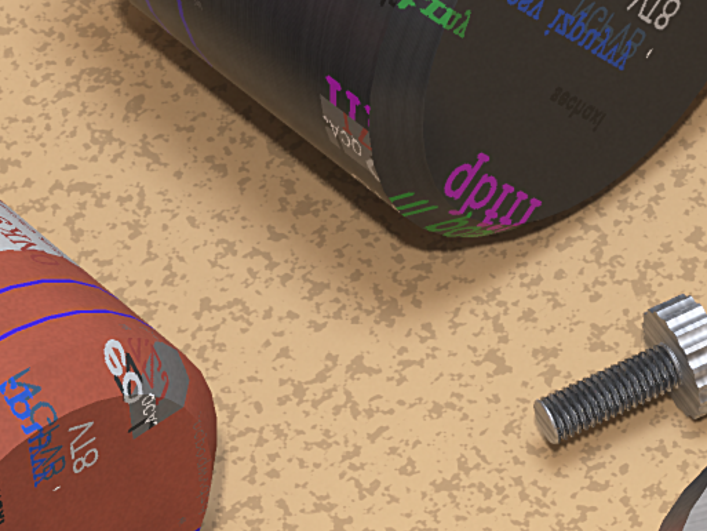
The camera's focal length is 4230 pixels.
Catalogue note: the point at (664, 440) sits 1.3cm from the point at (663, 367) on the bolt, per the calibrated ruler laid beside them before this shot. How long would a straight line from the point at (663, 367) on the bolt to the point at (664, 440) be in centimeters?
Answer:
1.3cm.
